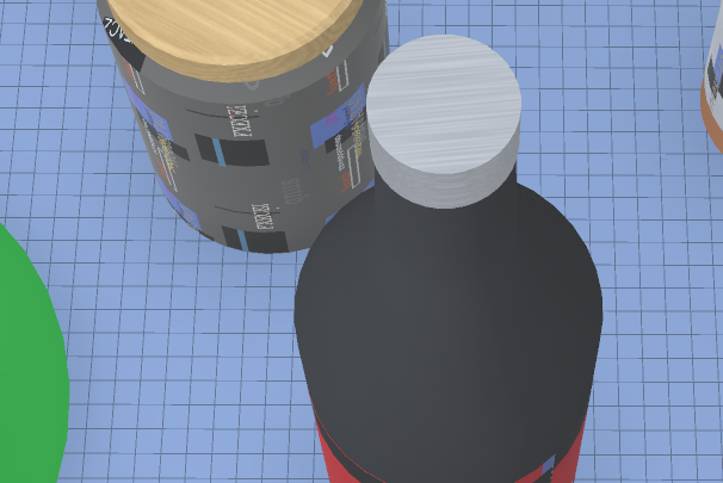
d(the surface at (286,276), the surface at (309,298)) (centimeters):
21.4
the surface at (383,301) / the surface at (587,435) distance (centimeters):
23.9
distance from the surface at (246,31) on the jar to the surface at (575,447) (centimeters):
15
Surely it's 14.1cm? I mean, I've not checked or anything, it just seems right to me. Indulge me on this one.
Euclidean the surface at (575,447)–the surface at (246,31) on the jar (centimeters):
15
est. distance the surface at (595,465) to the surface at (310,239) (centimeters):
12.4
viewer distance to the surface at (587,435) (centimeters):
67.2
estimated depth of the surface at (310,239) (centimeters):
69
